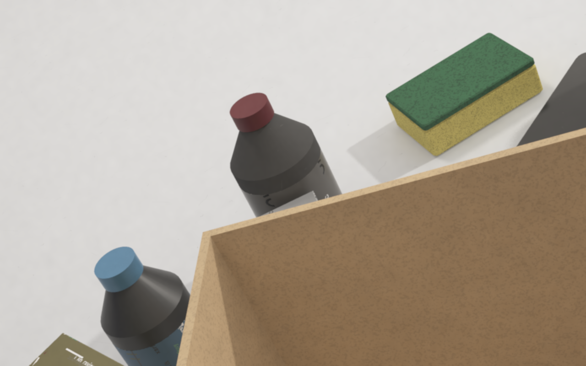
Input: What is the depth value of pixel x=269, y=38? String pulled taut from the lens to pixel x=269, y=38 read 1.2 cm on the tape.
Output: That 1.2 cm doesn't fit this picture. I'd estimate 1.19 m.
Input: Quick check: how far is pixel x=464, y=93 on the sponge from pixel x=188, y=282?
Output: 0.275 m
